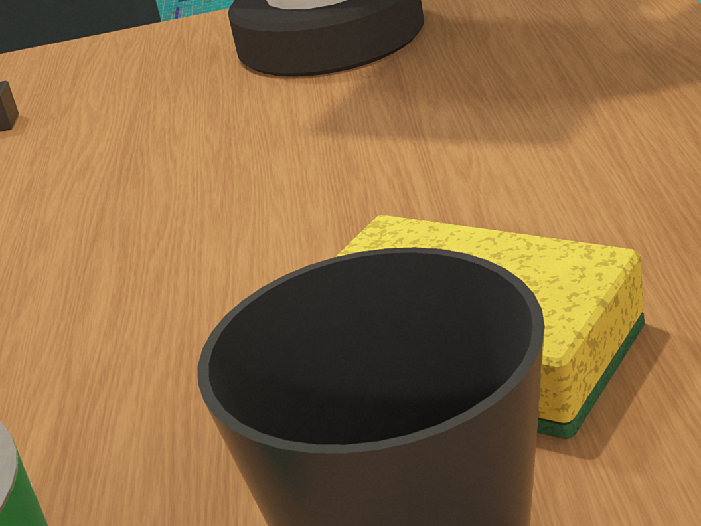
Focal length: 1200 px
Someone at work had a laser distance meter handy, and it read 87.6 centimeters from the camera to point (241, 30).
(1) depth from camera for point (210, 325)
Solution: roughly 59.9 centimeters
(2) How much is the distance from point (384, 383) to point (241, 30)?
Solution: roughly 50 centimeters
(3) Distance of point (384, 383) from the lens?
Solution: roughly 43.4 centimeters
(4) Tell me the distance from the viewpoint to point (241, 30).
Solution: 87.6 centimeters
